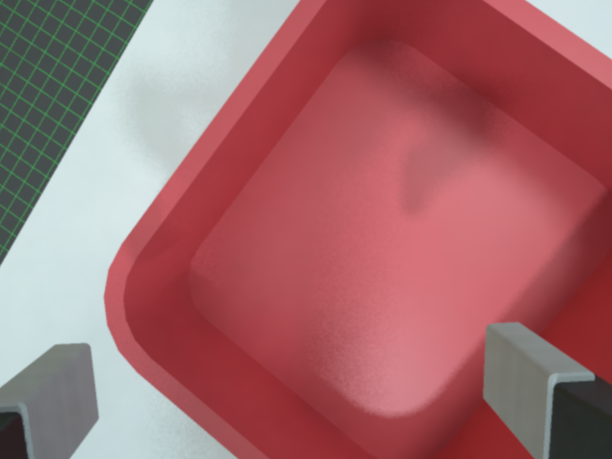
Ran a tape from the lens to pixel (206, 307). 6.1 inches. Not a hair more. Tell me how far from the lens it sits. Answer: 6.1 inches
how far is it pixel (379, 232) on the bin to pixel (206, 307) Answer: ~2.7 inches
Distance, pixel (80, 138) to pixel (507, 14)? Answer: ~5.9 inches
